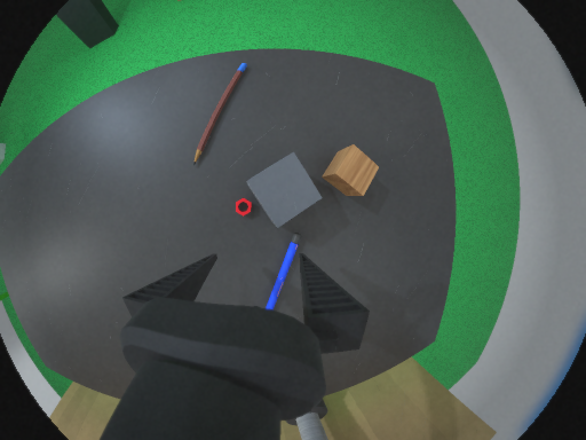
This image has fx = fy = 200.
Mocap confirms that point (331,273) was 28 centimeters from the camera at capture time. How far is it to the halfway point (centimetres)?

14 centimeters

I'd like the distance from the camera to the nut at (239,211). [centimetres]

About 23 centimeters

